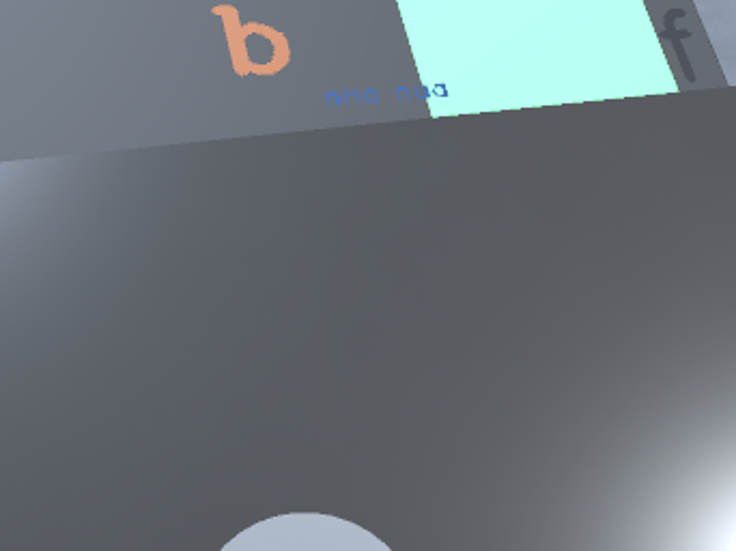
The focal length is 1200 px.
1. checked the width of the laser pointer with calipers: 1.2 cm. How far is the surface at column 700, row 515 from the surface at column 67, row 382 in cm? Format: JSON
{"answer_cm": 17.5}
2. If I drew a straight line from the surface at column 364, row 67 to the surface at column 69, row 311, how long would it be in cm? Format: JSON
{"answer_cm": 12.5}
